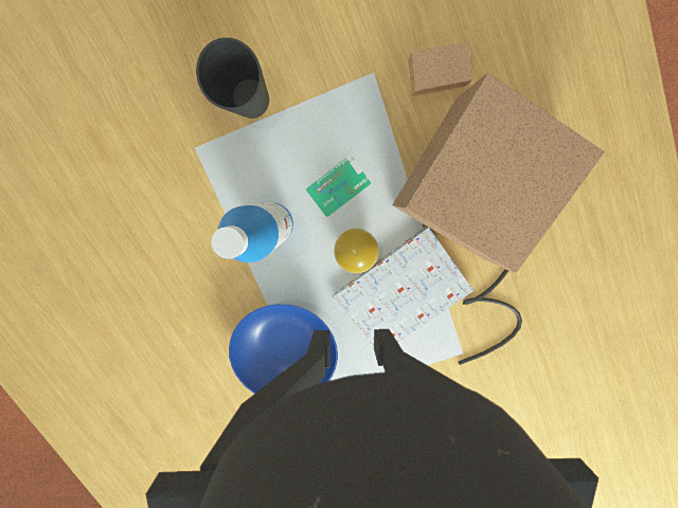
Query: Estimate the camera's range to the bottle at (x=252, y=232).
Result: 282 mm
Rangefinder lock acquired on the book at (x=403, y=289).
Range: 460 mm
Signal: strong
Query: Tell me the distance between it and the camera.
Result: 460 mm
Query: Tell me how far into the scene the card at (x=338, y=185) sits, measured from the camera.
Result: 439 mm
